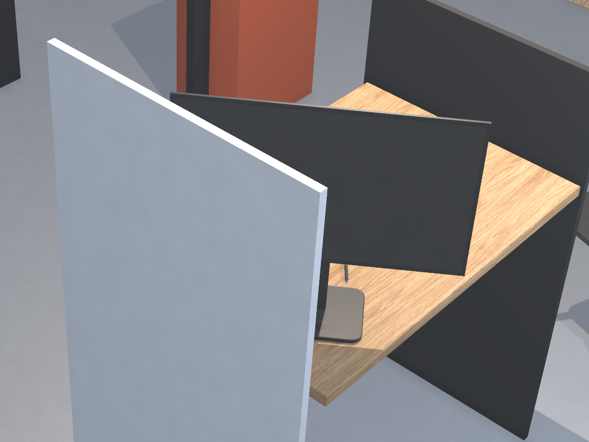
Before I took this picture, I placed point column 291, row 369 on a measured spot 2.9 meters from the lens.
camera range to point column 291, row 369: 2.9 meters
